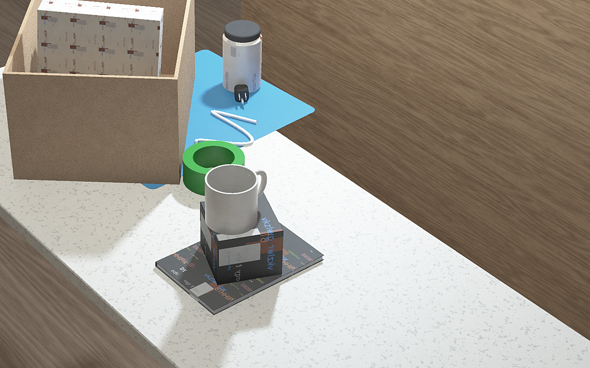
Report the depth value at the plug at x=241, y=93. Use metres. 2.56
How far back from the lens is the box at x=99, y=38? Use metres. 2.29
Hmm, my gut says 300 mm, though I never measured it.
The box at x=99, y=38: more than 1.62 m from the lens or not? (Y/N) Y
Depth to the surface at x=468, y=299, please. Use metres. 2.09
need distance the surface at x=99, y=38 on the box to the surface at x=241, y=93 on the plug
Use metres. 0.37
